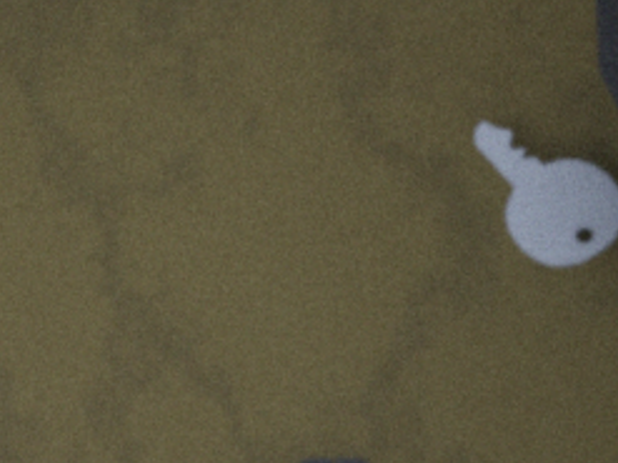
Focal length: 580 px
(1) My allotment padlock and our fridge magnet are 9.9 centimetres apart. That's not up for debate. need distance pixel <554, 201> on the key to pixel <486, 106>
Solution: 3.4 centimetres
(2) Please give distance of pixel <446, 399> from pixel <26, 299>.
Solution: 17.8 centimetres
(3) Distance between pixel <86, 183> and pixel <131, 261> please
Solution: 4.2 centimetres
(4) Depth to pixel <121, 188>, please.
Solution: 22.4 centimetres
